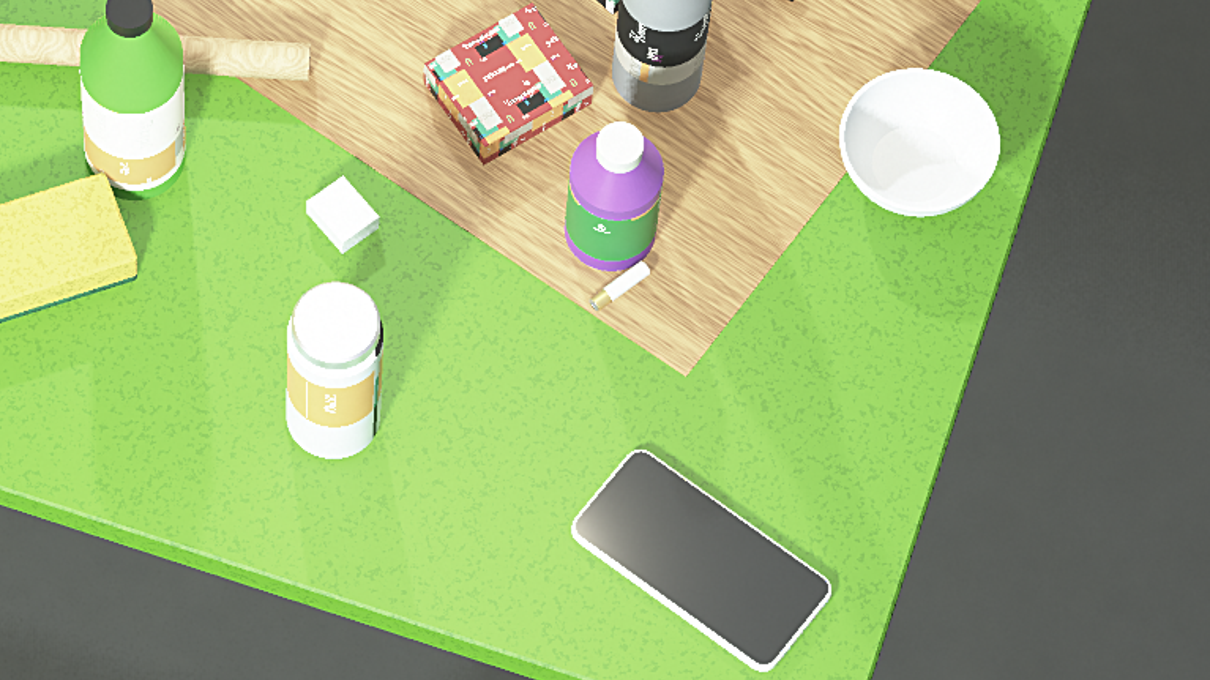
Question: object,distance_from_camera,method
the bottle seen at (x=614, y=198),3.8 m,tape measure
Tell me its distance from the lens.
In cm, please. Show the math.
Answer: Distance ≈ 380.0 cm, as given
No estimate is needed, so the answer is 380.0 cm.
